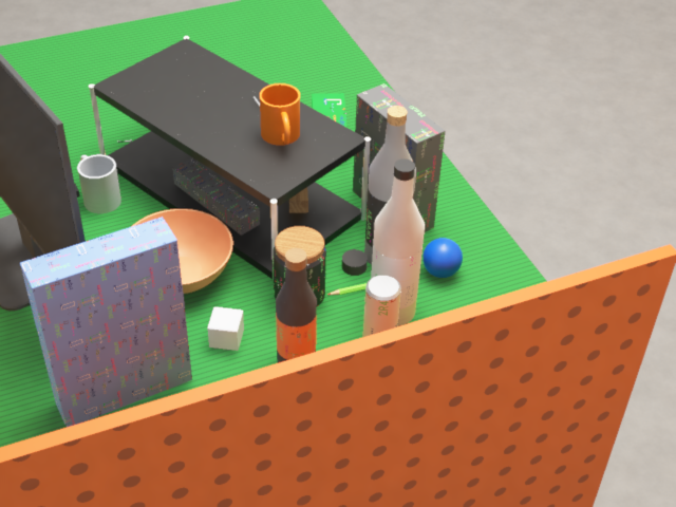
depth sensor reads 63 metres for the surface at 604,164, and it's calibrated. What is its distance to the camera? Roughly 3.1 metres. The 63 metres figure must have the wrong number or unit.
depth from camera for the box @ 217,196 approximately 1.83 metres
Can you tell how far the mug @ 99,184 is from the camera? approximately 1.83 metres
